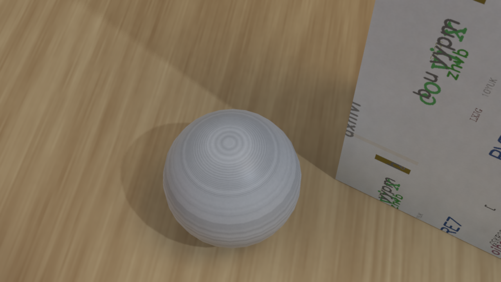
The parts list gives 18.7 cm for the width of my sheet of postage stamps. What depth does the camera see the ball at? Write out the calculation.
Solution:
Real size: about 5.4 cm
Opposite edges: (179, 134), (285, 222)
Size in pixels = sqrt((285 - 179)^2 + (222 - 134)^2) = 138 px
Focal length: about 610 px
Depth = focal length * real size / size in pixels = 610 * 5.4 / 138 = 23.9 cm
